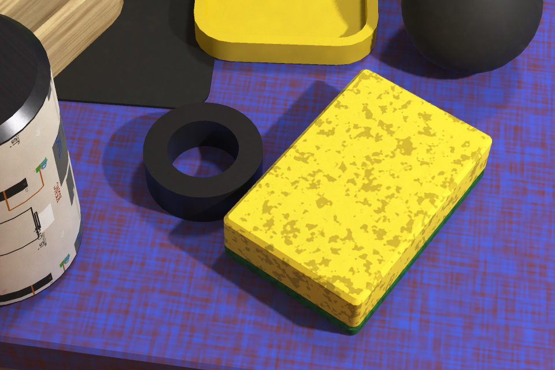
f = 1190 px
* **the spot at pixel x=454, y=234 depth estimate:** 527 millimeters
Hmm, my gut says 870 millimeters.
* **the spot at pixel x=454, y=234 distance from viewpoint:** 527 millimeters
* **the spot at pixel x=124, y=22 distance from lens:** 598 millimeters
